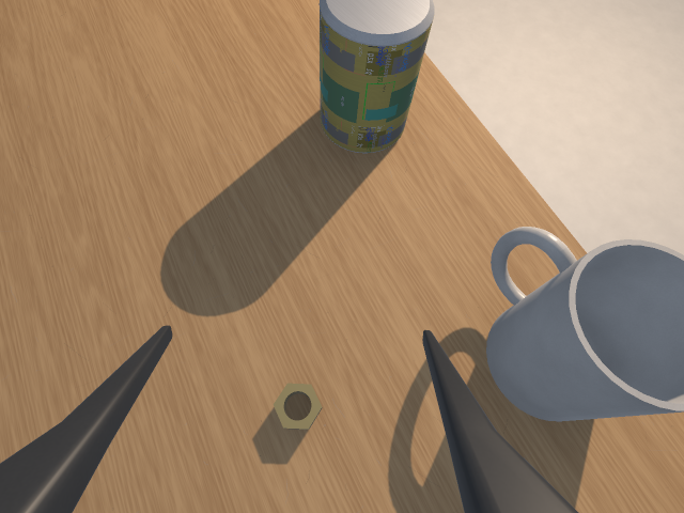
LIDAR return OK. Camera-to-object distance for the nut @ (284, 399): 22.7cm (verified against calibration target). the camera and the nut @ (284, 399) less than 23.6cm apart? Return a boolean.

True

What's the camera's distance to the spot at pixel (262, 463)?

~22.5cm

